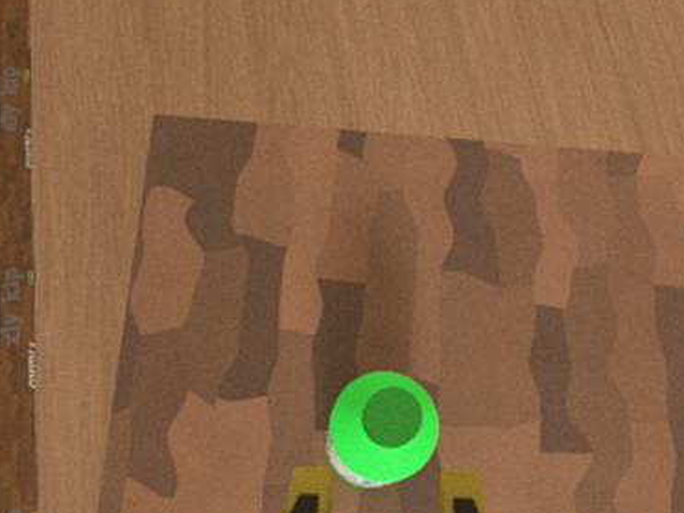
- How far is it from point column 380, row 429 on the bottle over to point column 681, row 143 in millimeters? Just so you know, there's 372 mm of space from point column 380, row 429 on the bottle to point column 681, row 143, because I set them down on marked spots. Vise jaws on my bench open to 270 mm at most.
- 372 mm
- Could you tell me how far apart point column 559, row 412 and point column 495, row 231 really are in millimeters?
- Straight line: 138 mm.
